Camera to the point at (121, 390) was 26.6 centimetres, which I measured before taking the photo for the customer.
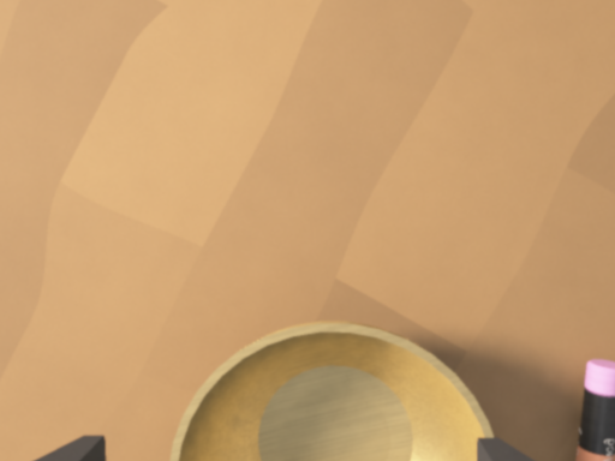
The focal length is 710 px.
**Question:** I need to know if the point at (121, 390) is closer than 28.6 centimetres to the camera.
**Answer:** Yes

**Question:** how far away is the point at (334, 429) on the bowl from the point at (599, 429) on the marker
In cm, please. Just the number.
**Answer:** 9.2

